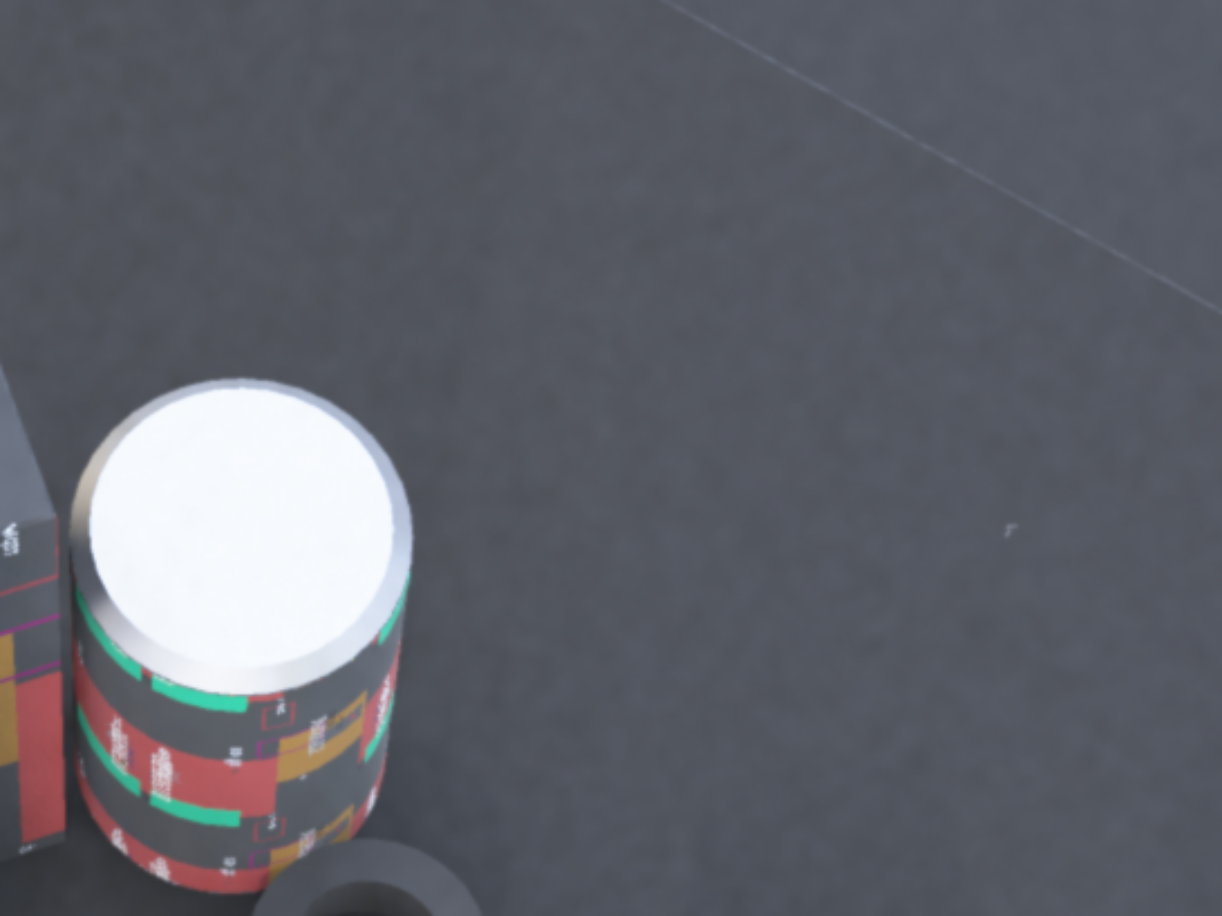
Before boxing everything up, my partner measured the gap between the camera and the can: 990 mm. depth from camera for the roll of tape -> about 1082 mm
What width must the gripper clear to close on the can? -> about 64 mm
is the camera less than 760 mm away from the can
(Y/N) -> N
